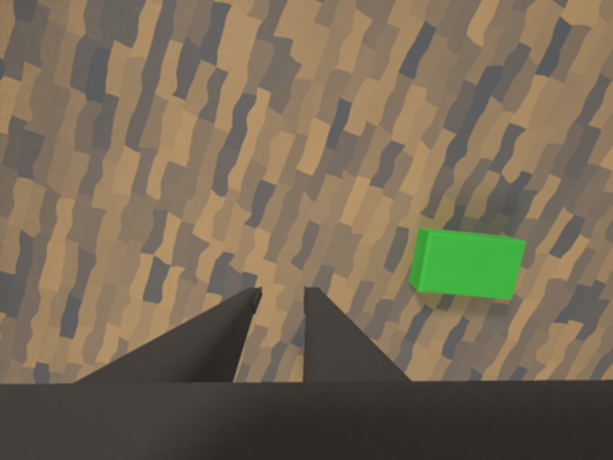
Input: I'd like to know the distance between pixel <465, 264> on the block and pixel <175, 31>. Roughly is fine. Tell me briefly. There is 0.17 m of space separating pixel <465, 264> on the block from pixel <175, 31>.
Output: I'll go with the given 0.17 m.
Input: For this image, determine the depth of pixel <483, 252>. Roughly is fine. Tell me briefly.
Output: The camera is 0.13 m from pixel <483, 252>.
